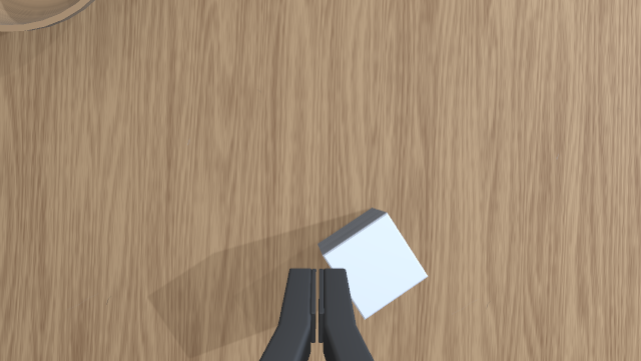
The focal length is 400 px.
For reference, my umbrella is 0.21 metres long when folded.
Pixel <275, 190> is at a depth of 0.224 metres.
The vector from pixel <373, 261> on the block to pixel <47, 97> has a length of 0.19 metres.
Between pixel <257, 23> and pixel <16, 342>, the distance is 0.214 metres.
